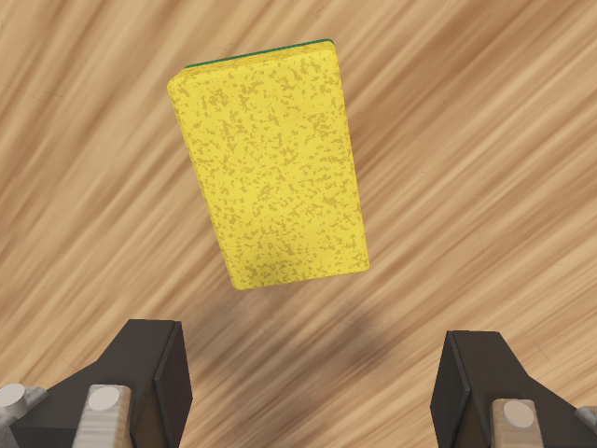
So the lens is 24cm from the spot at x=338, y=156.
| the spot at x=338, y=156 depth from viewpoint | 24cm |
